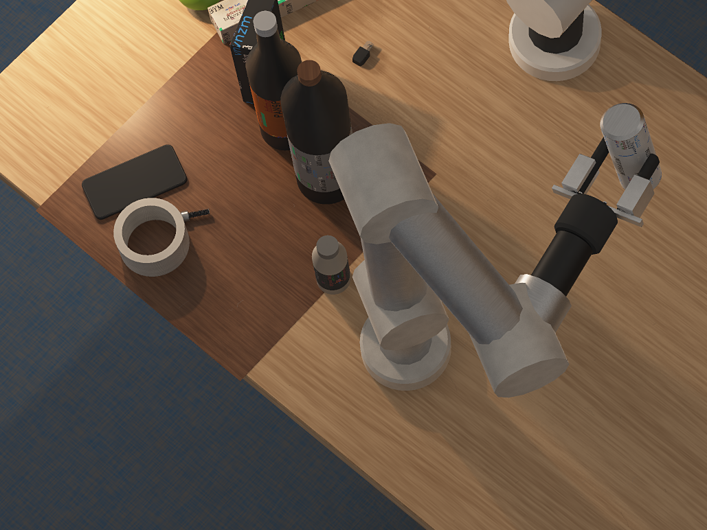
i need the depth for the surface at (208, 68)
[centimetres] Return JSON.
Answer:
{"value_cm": 296}
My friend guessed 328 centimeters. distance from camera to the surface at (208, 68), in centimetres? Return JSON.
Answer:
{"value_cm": 296}
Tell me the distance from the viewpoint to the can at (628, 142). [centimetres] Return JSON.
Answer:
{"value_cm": 239}
